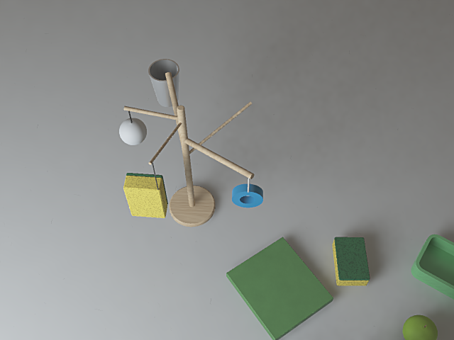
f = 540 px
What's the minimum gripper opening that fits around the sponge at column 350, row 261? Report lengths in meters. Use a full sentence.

In reality, the sponge at column 350, row 261 is 0.075 meters wide.

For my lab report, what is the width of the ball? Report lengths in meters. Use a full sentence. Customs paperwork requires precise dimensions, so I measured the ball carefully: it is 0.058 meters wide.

The ball has a width of 0.058 meters.

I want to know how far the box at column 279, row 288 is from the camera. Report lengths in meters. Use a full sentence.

The distance between the lens and the box at column 279, row 288 is 1.301 meters.

